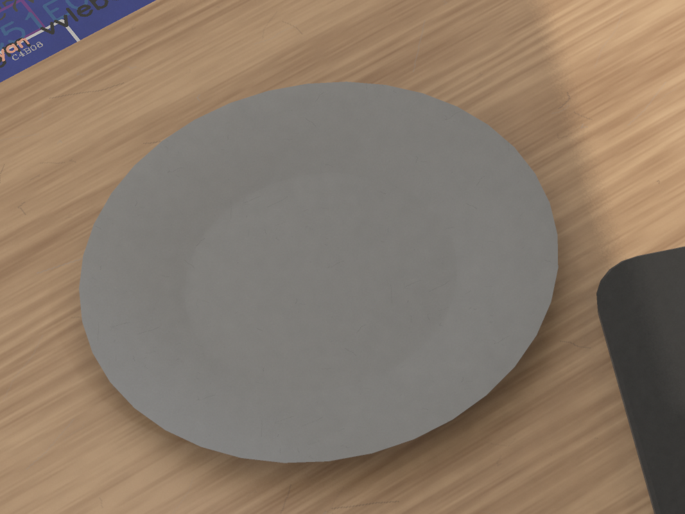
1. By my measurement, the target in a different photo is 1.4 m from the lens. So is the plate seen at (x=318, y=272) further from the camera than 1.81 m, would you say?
no
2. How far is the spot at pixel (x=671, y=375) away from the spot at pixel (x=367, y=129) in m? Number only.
0.22
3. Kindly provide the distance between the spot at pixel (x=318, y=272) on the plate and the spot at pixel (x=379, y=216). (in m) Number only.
0.05
